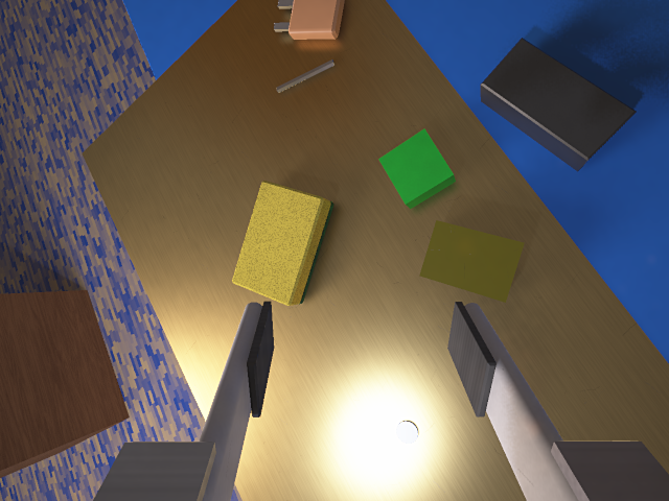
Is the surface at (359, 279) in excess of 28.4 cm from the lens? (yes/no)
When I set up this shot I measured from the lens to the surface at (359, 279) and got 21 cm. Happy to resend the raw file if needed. no
